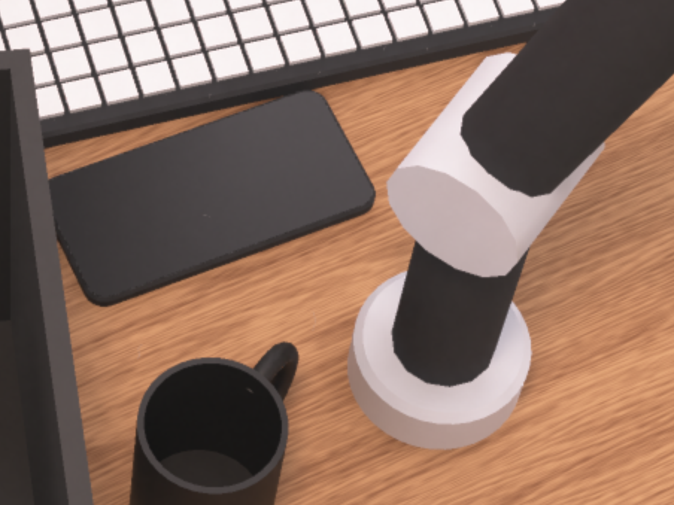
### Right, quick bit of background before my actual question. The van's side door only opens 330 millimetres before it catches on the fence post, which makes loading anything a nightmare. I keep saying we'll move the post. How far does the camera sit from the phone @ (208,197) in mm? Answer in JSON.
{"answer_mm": 1329}

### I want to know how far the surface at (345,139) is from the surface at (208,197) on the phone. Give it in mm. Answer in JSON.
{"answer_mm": 77}

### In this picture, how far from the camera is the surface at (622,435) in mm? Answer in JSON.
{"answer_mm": 1297}

